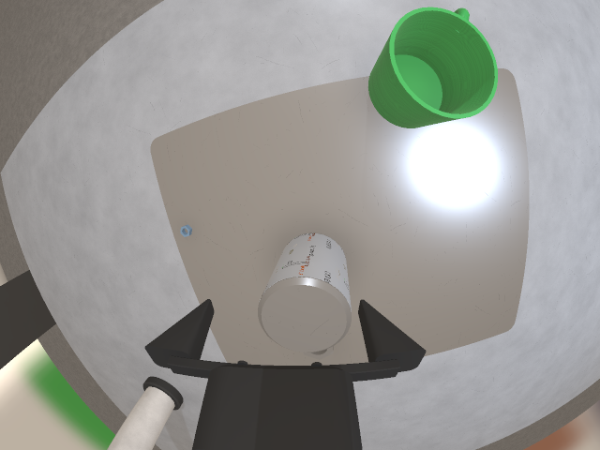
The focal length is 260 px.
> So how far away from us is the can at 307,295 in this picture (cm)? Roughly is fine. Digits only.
18
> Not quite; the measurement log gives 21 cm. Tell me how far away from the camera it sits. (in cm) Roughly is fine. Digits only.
21
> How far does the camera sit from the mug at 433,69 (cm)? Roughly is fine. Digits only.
25
